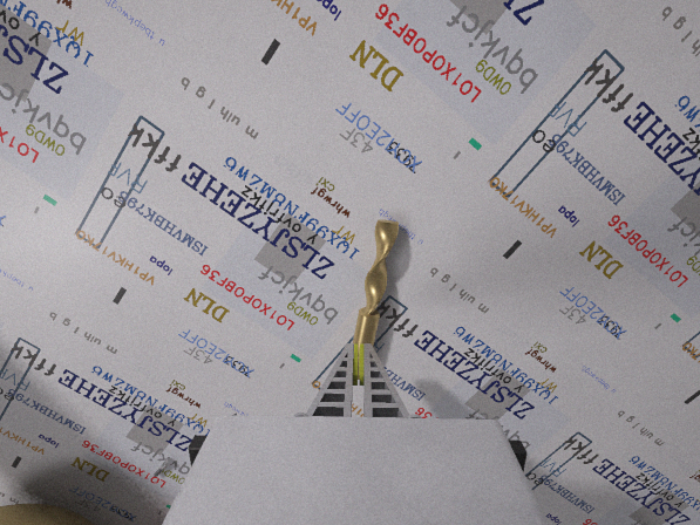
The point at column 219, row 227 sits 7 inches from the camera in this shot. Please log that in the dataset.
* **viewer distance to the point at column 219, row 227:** 7 inches
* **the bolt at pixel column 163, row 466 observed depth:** 9 inches
